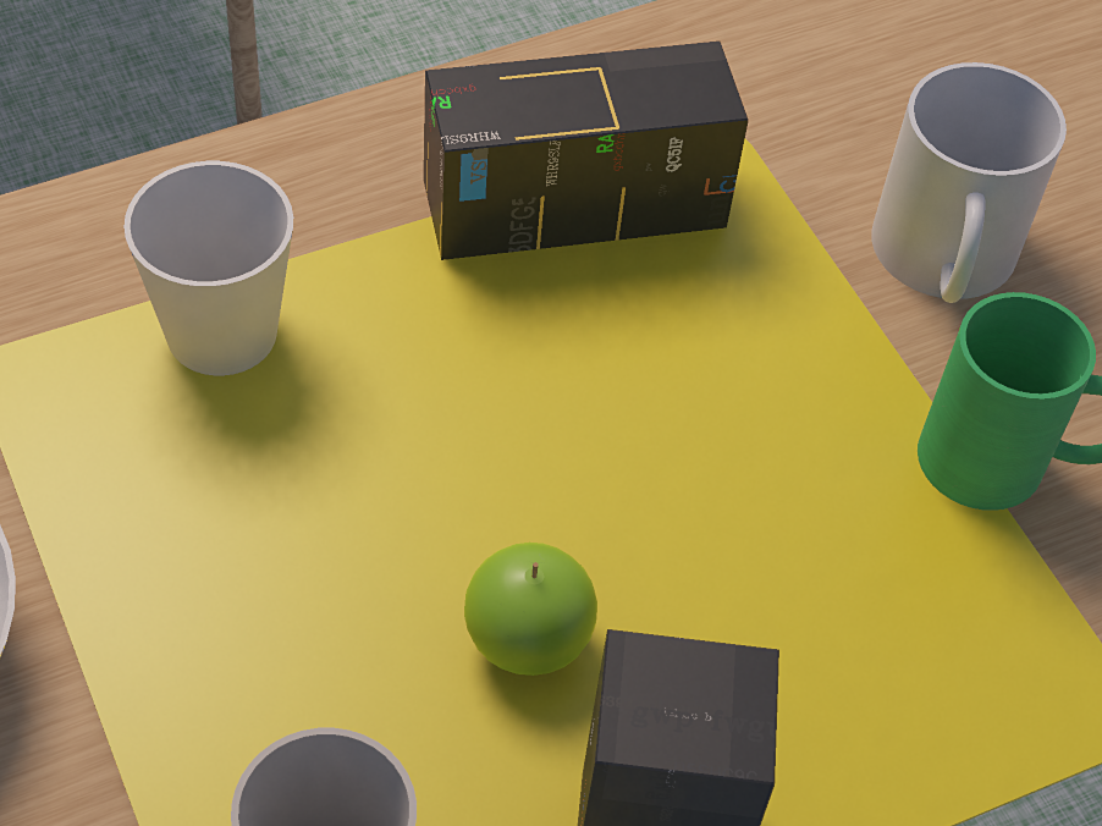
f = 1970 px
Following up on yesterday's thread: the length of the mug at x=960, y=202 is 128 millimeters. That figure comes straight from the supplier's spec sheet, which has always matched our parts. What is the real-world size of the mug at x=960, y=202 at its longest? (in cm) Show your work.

Physical size ≈ 12.8 cm (from the question)
There's nothing to calculate: the length is 12.8 cm.
